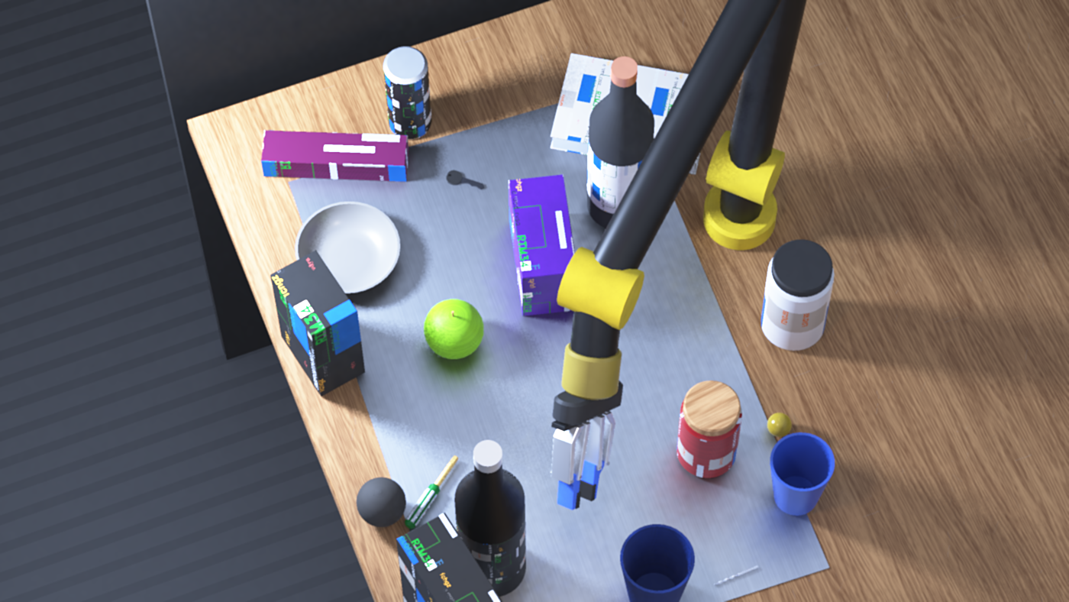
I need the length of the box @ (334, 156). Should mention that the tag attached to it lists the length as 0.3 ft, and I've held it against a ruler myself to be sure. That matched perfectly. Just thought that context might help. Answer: 0.3 ft
